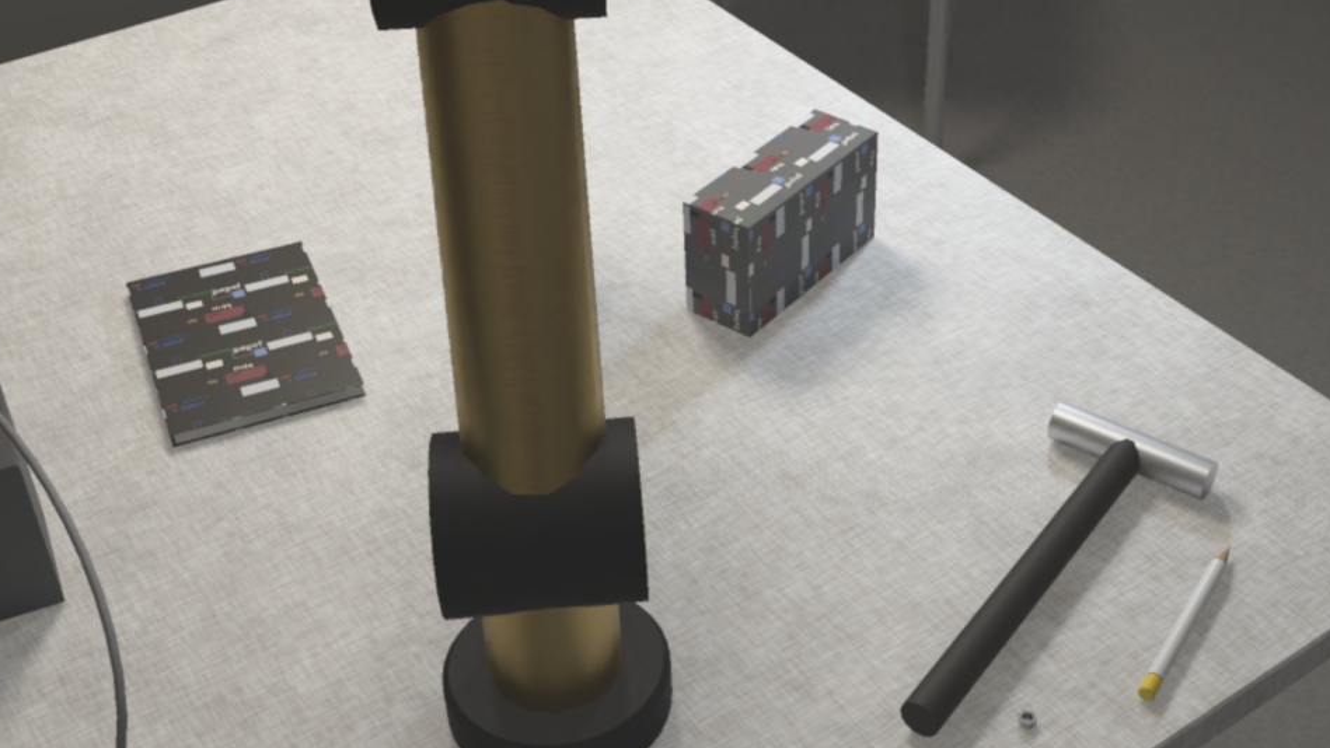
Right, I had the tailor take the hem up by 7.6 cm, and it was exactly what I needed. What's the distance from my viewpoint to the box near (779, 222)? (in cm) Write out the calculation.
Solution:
Physical span ~ 18.7 cm
Opposite edges: (685, 295), (877, 138)
Span in pixels = sqrt((877 - 685)**2 + (295 - 138)**2) = 248 px
Focal length ~ 1800 px
Distance from the camera = focal length * physical span / span in pixels = 1800 * 18.7 / 248 = 135.7 cm
